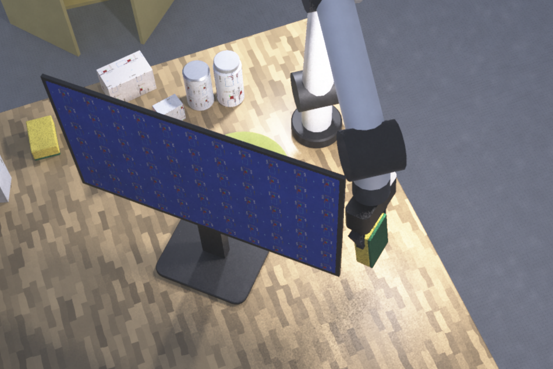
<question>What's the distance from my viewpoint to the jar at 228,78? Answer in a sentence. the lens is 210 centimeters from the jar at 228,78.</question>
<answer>Along the camera's viewing axis, the jar at 228,78 is 210 centimeters out.</answer>
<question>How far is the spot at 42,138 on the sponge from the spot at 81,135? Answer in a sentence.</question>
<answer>Going straight from the spot at 42,138 on the sponge to the spot at 81,135 covers 41 centimeters.</answer>
